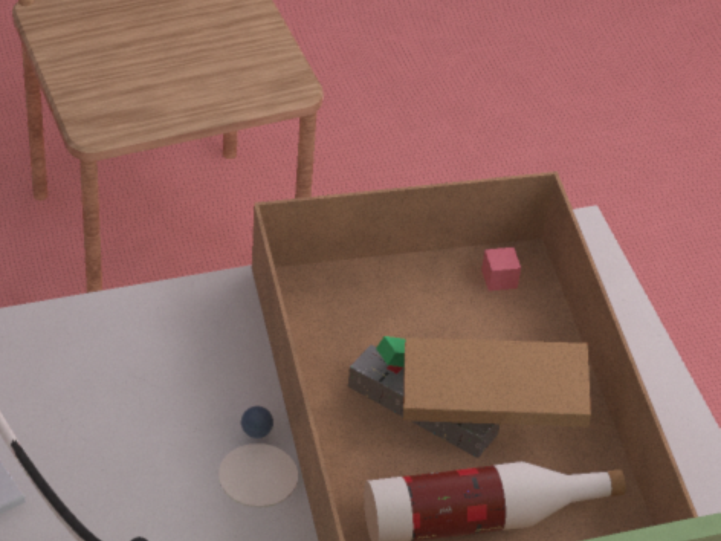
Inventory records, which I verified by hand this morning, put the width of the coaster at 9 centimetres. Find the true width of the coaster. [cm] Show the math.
Physical size = 9.0 cm, as given
There's nothing to calculate: the width is 9.0 cm.
